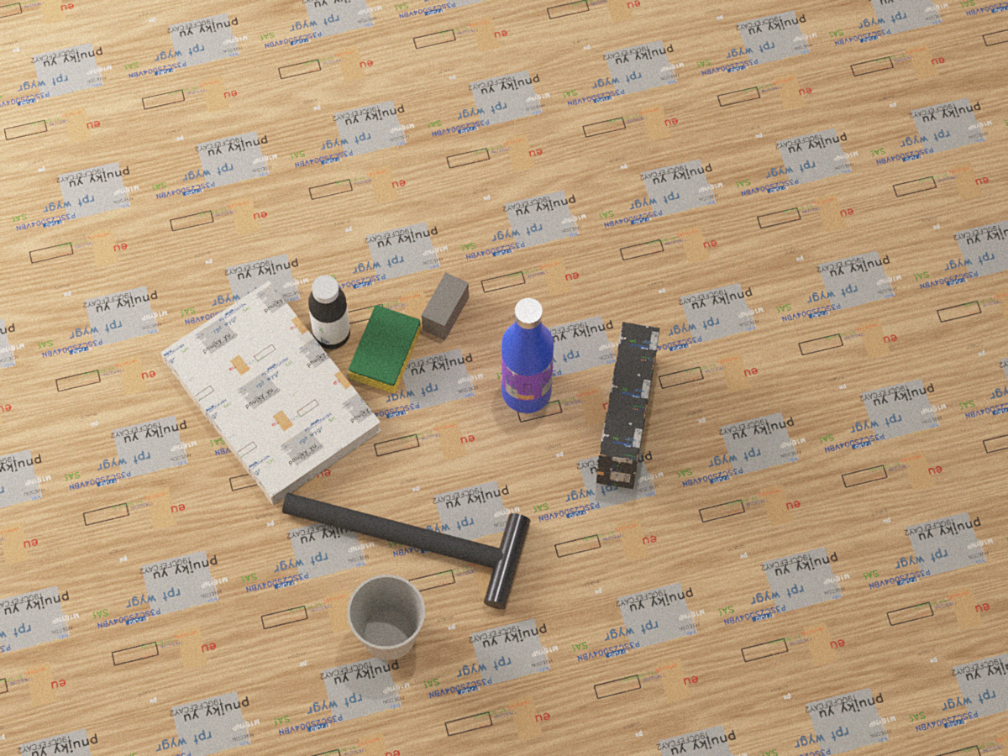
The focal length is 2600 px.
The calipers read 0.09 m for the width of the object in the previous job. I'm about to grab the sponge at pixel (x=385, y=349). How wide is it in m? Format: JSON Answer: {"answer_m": 0.06}
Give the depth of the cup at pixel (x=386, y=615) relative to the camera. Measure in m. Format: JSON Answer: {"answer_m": 2.99}
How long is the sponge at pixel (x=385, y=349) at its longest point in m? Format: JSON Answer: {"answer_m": 0.1}
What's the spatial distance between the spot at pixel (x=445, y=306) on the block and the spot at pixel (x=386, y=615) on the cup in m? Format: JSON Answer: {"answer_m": 0.38}
